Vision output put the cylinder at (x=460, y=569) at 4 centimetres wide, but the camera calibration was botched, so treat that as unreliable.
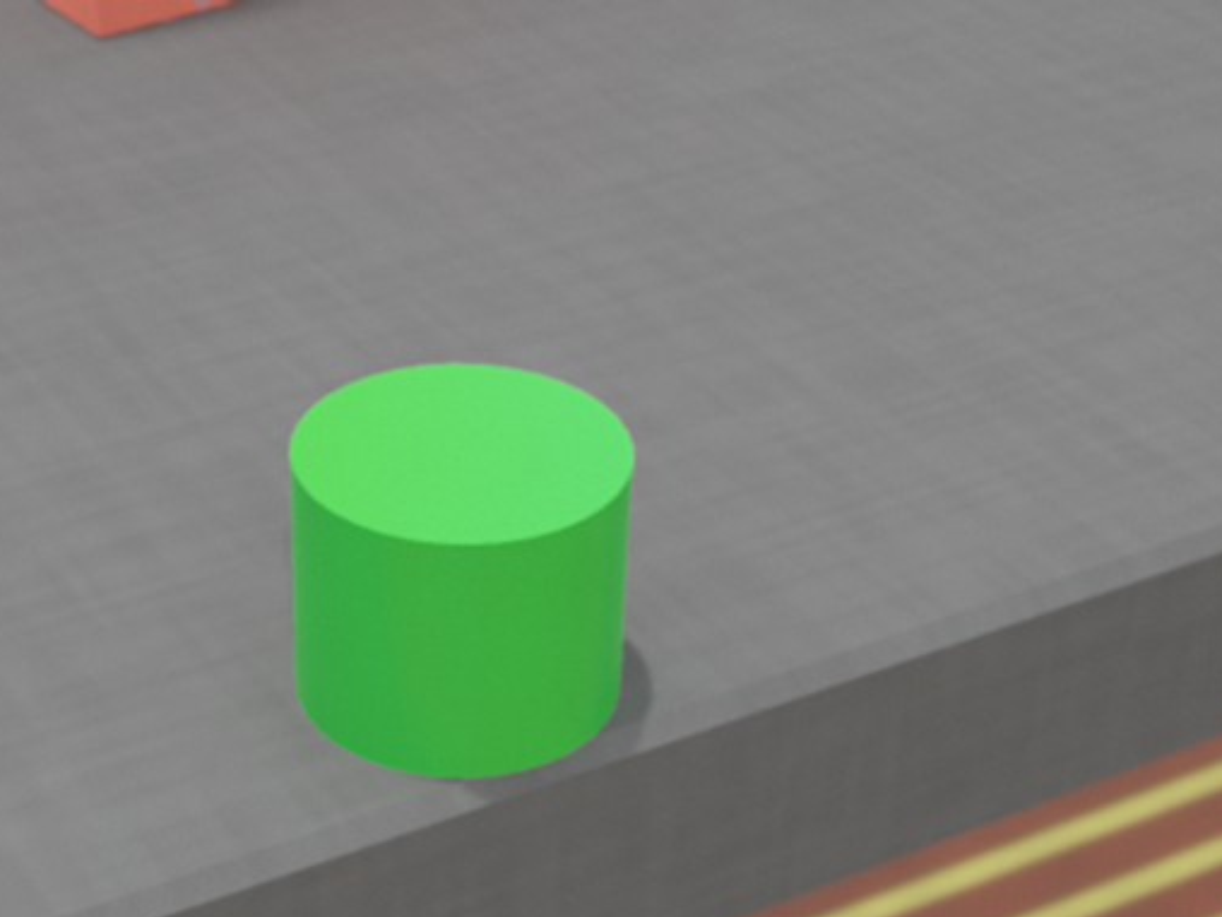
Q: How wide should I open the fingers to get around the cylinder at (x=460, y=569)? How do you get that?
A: Distance from the camera ≈ 25.5 cm
Opposite edges: (294, 571), (624, 571)
Span in the image = 624 − 294 = 330 px
Focal length ≈ 2830 px
True span = distance from the camera × span in the image / focal length = 25.5 × 330 / 2830 = 3.0 cm
